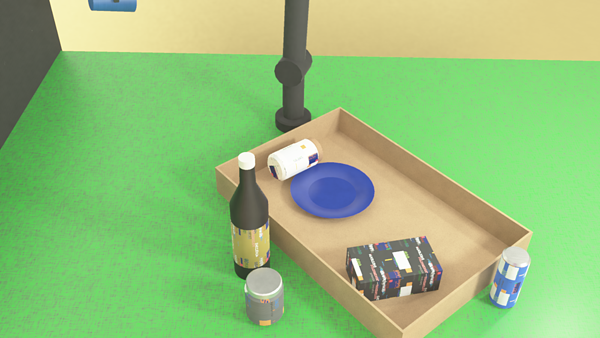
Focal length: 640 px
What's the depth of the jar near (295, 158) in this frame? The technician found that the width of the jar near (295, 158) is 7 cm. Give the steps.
Physical span = 7.0 cm (as stated)
Edge pixels: (289, 146), (301, 171)
Apparent span = √((301 - 289)² + (171 - 146)²) = 28 px
Depth = focal length × physical span / apparent span = 640 × 7.0 / 28 = 160.0 cm
